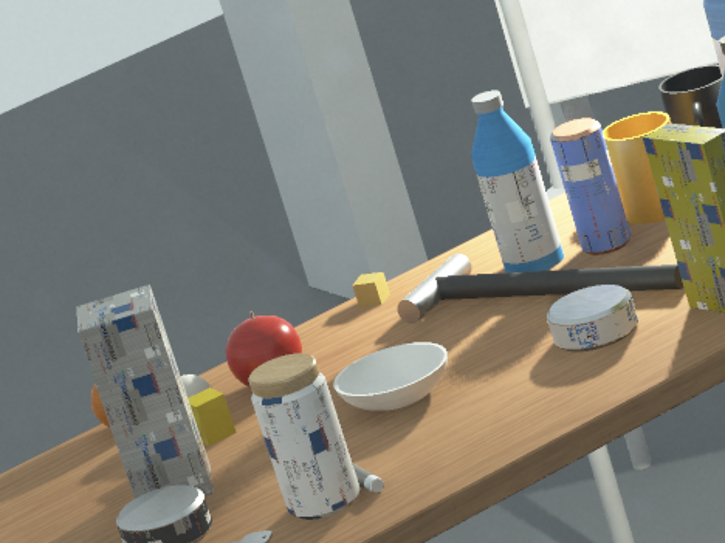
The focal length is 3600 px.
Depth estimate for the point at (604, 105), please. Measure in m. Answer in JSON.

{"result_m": 6.96}

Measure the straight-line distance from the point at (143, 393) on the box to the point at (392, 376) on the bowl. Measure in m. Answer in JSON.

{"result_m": 0.28}

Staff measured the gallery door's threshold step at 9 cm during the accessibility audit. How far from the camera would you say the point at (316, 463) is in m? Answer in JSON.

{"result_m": 3.25}

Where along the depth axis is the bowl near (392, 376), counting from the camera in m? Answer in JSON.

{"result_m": 3.53}

